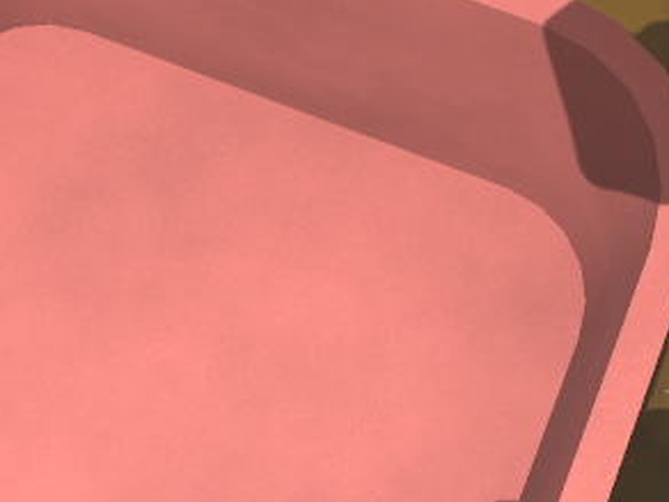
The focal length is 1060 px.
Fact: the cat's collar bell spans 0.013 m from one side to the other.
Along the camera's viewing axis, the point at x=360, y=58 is 0.206 m out.
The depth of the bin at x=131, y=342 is 0.238 m.
